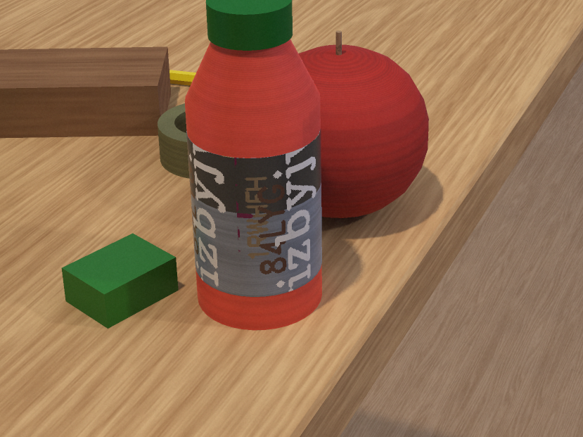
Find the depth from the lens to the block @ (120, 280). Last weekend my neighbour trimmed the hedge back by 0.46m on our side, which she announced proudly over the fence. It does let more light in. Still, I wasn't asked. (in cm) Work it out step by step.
True size ≈ 4.3 cm
Edge pixels: (72, 304), (171, 254)
Size in the image = √((171 - 72)² + (304 - 254)²) = 111 px
Focal length ≈ 1170 px
Depth = focal length · true size / size in the image = 1170 · 4.3 / 111 = 45.3 cm
